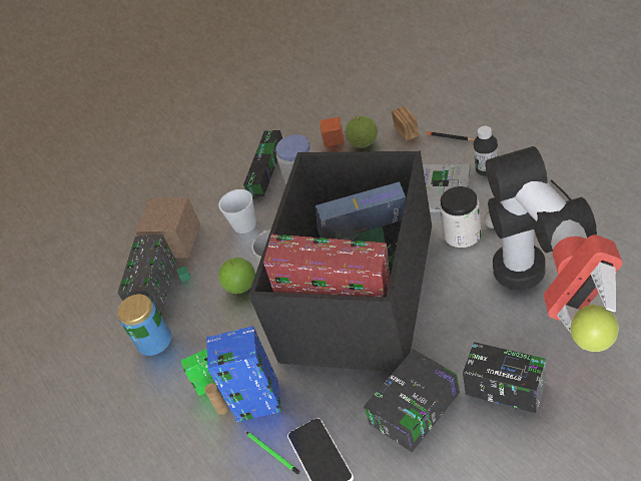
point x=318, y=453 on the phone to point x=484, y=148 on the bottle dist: 76.6 centimeters
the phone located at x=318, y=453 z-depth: 141 centimeters
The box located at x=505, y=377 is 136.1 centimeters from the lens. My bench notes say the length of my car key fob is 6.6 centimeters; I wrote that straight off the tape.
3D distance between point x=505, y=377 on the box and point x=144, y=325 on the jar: 70.8 centimeters
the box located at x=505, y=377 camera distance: 136.1 centimeters
